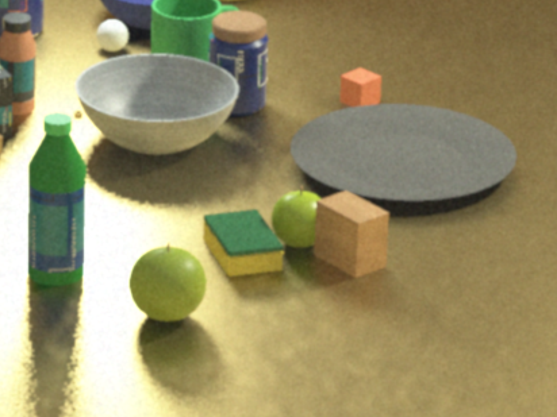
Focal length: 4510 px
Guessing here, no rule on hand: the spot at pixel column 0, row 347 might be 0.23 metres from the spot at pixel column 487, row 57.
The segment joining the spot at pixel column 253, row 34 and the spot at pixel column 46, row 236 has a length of 0.48 metres.
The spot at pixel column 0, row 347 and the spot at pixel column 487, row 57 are 0.92 metres apart.
